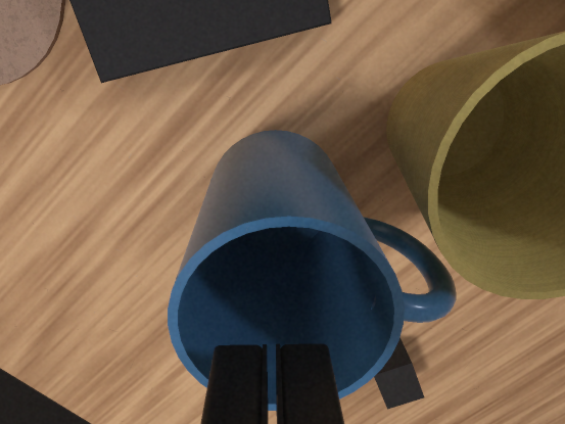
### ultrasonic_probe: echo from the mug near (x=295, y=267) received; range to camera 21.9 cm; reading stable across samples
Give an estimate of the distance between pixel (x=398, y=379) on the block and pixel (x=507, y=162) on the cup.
13.9 cm

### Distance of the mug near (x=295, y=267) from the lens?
21.9 cm

